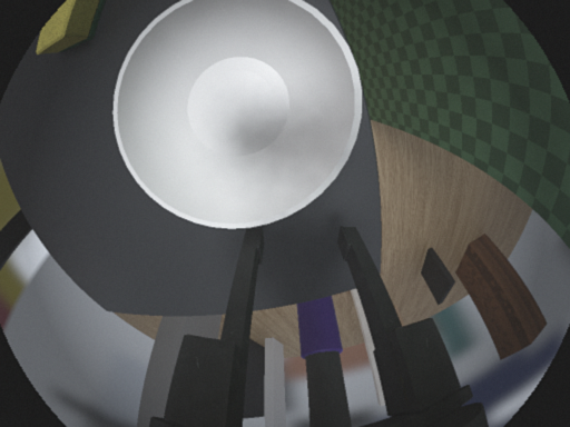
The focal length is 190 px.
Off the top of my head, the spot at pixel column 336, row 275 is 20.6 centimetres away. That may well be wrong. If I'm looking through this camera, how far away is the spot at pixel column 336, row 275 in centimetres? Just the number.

17.8

